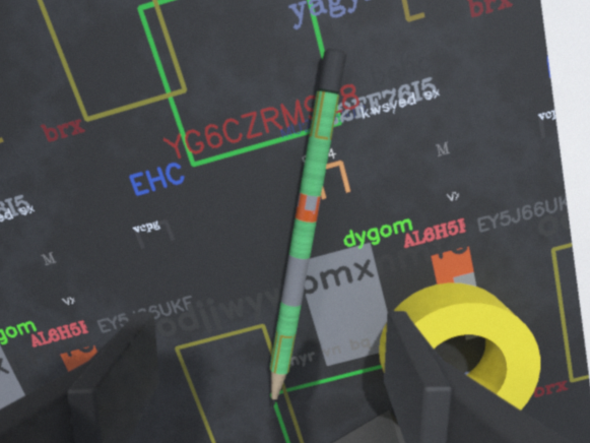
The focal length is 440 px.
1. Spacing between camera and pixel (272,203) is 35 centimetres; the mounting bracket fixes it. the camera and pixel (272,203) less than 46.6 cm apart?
Yes.
